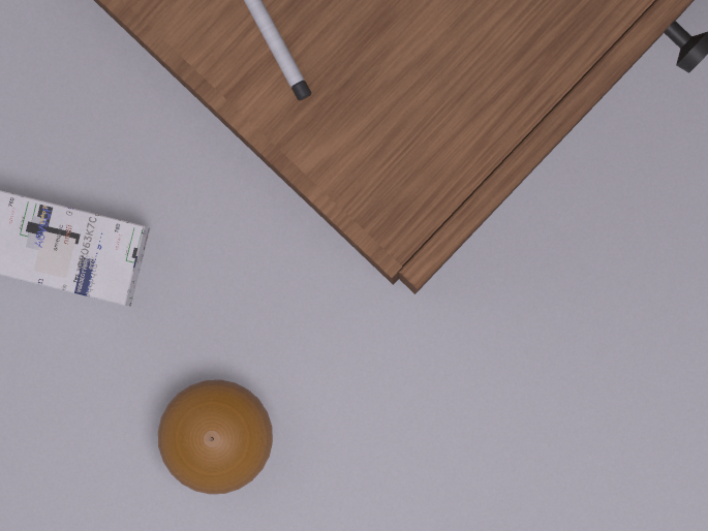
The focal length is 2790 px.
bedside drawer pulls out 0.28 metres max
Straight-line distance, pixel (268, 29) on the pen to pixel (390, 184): 0.11 metres.
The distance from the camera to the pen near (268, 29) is 1.52 metres.
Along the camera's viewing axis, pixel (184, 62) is 1.53 metres out.
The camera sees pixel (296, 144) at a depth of 1.53 metres.
